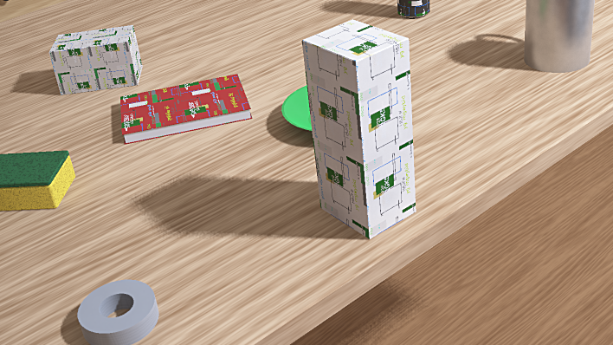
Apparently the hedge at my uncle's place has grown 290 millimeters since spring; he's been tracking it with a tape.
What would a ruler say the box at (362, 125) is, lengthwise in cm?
21.5cm.
